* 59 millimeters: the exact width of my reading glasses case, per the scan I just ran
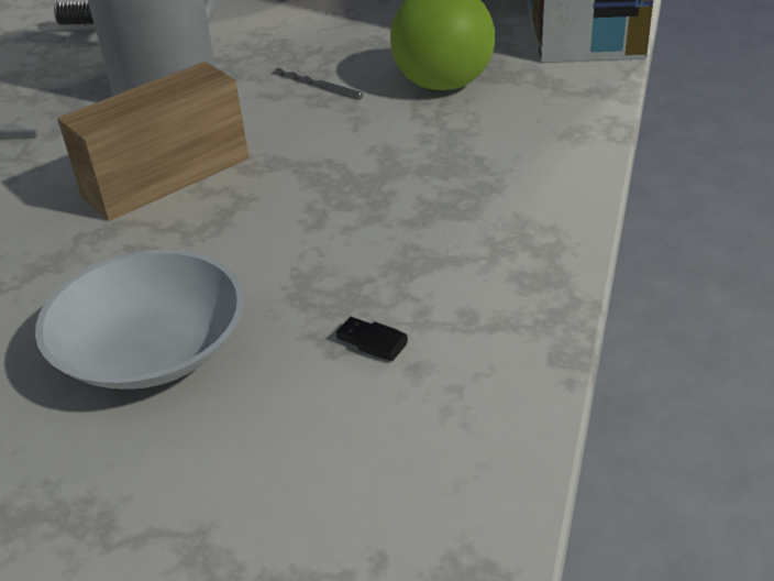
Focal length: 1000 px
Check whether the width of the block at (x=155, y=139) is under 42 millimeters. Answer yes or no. no
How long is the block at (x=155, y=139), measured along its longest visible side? about 93 millimeters
